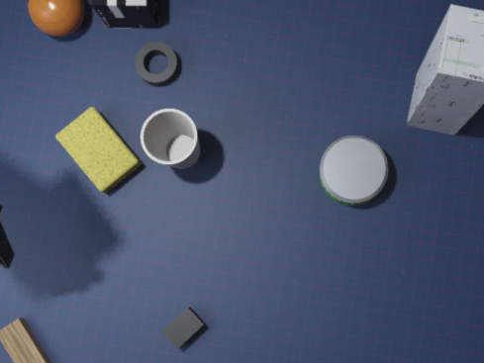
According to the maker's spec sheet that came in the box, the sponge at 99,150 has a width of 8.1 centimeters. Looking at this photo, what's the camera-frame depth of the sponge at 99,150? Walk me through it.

True size = 8.1 cm (given)
Edge pixels: (80, 165), (117, 135)
Size in pixels = √((117 - 80)² + (165 - 135)²) = 48 px
Focal length ≈ 680 px
Distance from the camera = focal length × true size / size in pixels = 680 × 8.1 / 48 = 114.8 cm
